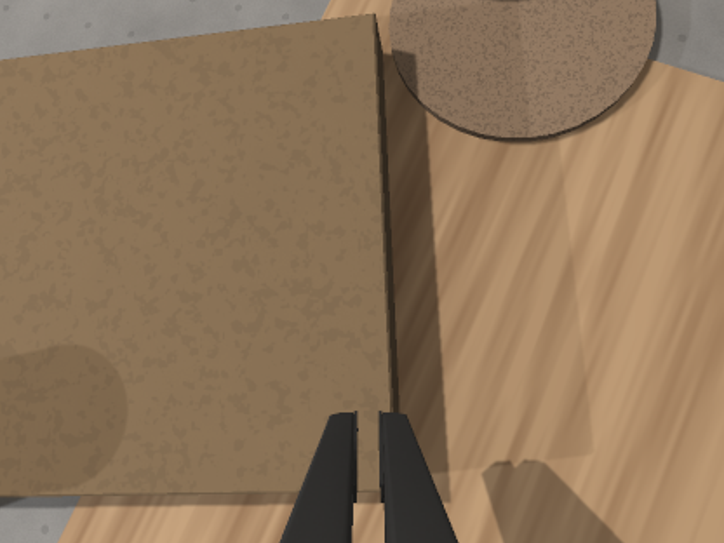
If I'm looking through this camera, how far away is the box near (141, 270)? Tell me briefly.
Estimated at 188 millimetres.
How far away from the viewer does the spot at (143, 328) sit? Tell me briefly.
183 millimetres from the camera.
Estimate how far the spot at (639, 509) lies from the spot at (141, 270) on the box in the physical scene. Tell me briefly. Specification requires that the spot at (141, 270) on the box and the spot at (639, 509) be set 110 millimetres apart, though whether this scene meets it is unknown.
That's roughly 183 millimetres.
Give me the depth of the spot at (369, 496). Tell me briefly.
I'd estimate 186 millimetres.
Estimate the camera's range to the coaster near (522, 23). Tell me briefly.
Roughly 206 millimetres from the viewpoint.
